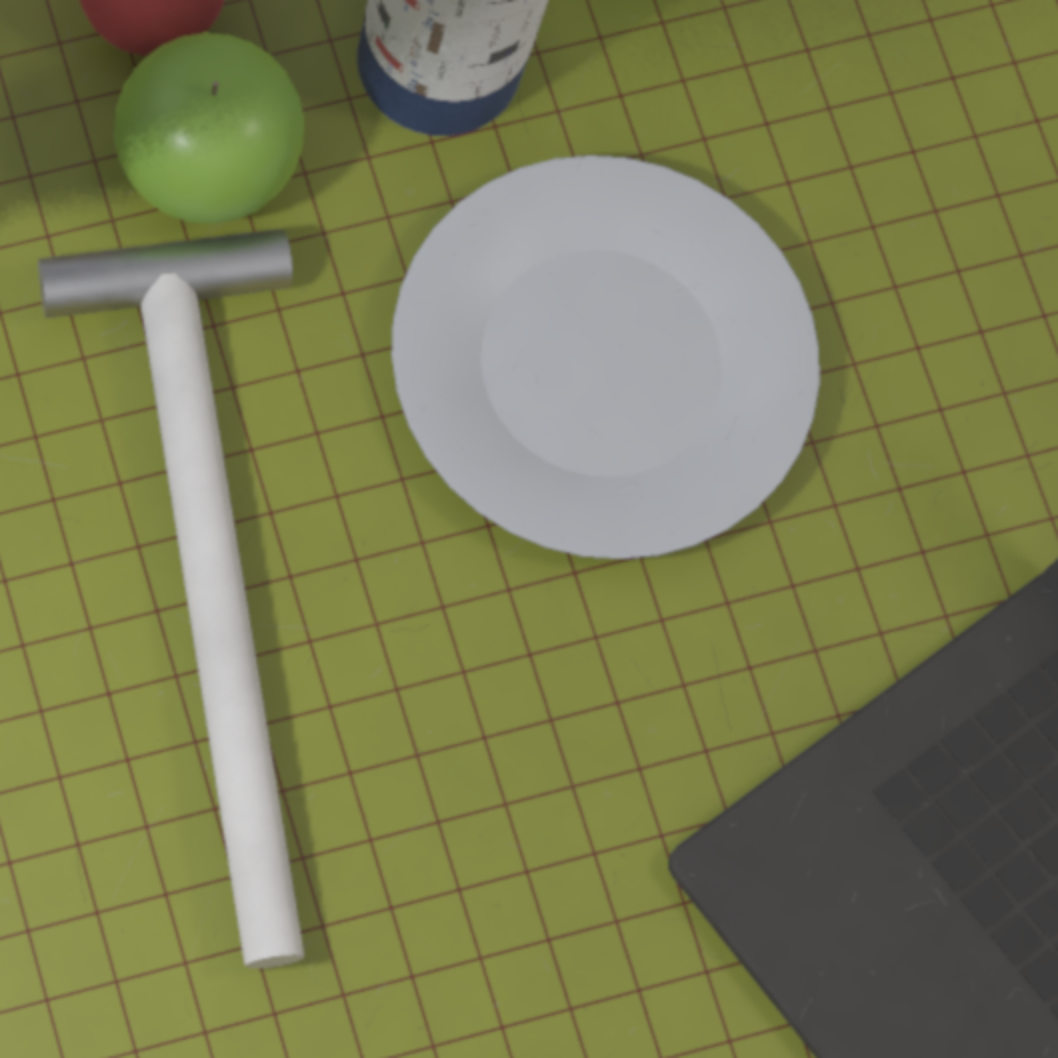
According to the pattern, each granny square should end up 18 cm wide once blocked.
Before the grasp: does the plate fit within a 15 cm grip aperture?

no

